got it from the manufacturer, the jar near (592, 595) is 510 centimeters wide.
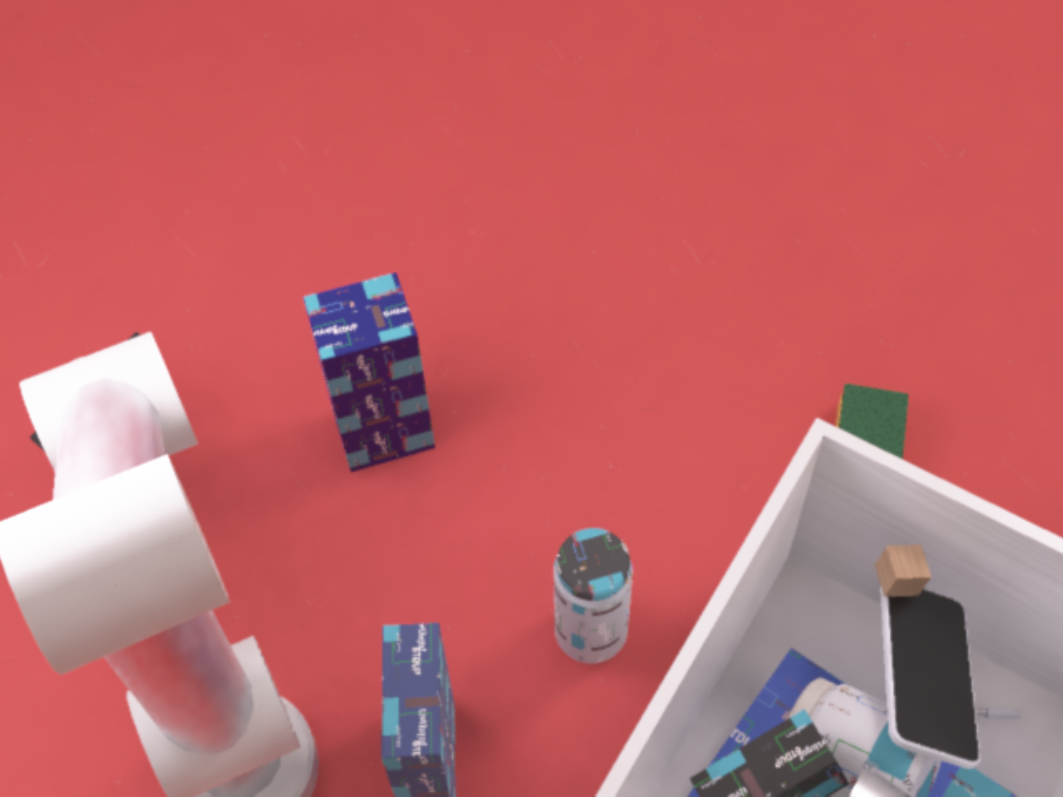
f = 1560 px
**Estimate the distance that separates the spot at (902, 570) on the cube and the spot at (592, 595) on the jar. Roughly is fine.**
23 centimeters

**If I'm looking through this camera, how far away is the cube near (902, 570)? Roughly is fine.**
116 centimeters

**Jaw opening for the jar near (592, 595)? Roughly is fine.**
I think there's been a mix-up: it looks like 6 centimeters, not 510 centimeters.

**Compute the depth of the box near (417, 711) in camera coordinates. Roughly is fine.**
110 centimeters

